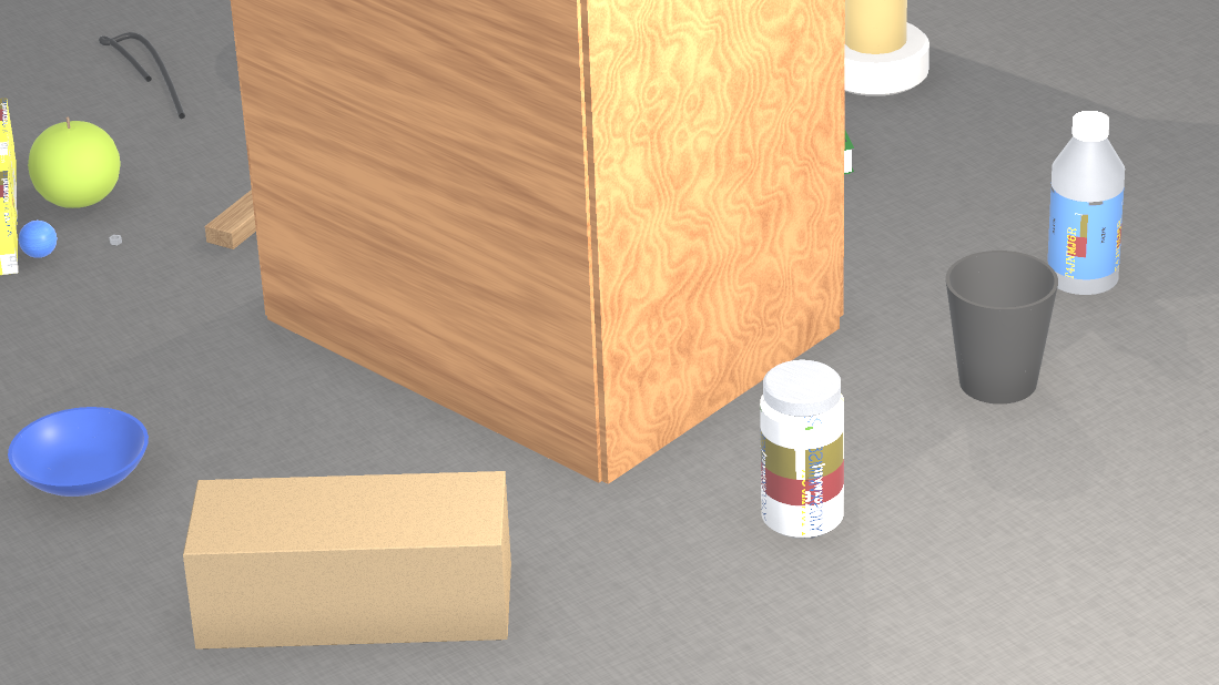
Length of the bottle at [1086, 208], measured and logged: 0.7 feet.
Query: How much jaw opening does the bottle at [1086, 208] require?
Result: 0.3 feet
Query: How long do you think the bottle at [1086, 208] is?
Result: 0.7 feet
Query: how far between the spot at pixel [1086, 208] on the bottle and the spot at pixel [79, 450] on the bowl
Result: 3.7 feet
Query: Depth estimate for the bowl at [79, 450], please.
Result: 10.7 feet
